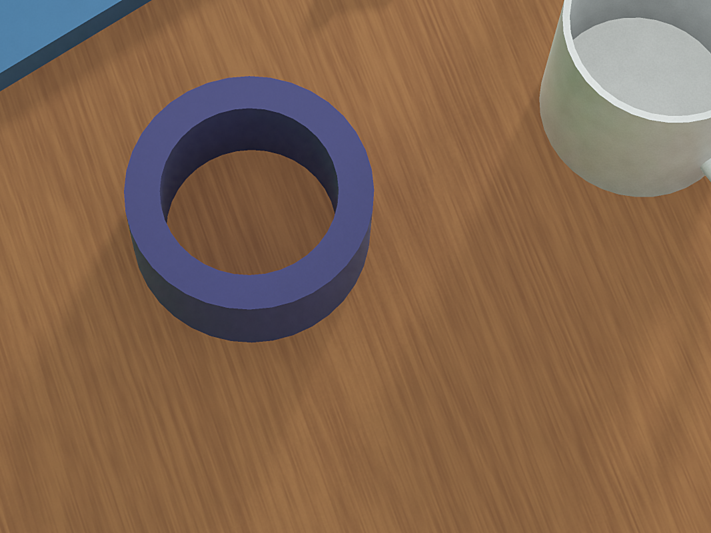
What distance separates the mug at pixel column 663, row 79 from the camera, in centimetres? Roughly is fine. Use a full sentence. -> The camera sees the mug at pixel column 663, row 79 at a depth of 95 cm.
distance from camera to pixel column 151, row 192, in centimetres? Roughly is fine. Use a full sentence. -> Pixel column 151, row 192 is at a depth of 88 cm.
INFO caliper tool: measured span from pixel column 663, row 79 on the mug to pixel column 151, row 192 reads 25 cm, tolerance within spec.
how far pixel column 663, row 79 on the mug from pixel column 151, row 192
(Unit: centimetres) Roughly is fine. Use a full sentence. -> Measured in 3D, the distance from pixel column 663, row 79 on the mug to pixel column 151, row 192 is 25 cm.
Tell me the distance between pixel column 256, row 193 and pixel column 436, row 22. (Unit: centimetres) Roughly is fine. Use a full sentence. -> Pixel column 256, row 193 and pixel column 436, row 22 are 12 cm apart.
